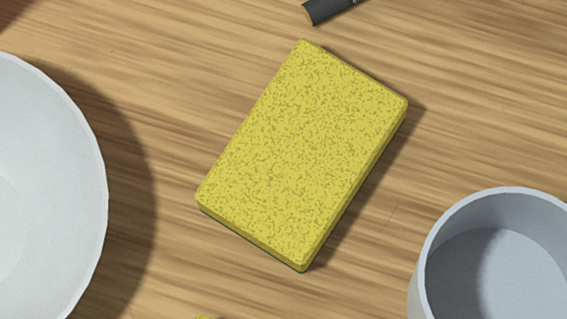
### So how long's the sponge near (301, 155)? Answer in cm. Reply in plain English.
The span of the sponge near (301, 155) along its longest direction is 10.8 cm.

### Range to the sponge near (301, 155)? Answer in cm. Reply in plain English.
The distance between the lens and the sponge near (301, 155) is 67.6 cm.

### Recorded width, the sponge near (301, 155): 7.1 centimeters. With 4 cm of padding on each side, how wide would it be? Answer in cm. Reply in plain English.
That would be 15.1 cm.

